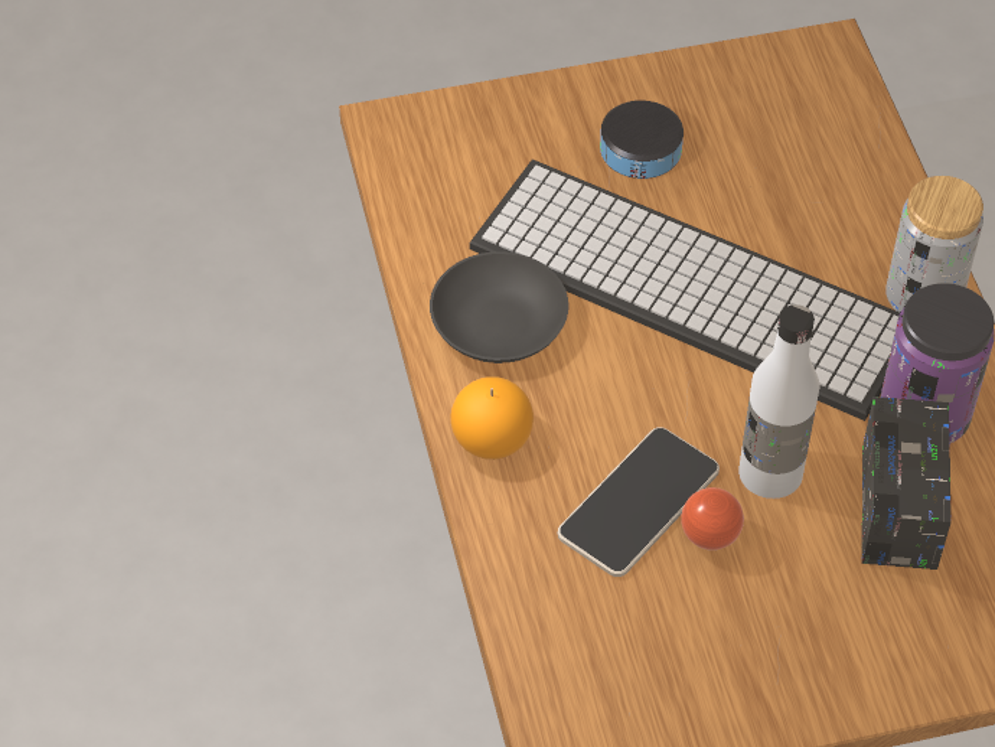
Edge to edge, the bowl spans 13 centimetres.
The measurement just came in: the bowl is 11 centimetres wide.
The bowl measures 11 centimetres across.
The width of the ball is 4 centimetres.
